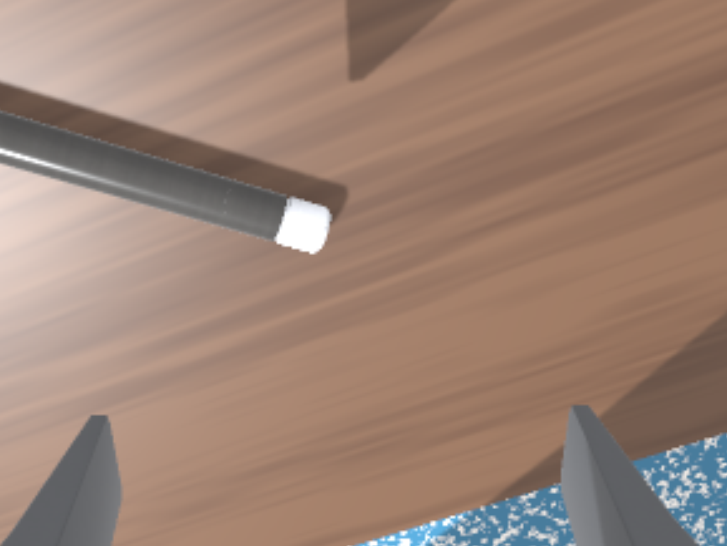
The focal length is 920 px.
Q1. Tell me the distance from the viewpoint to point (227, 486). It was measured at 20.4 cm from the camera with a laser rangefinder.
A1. 20.4 cm

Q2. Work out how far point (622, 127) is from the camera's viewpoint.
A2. 16.2 cm

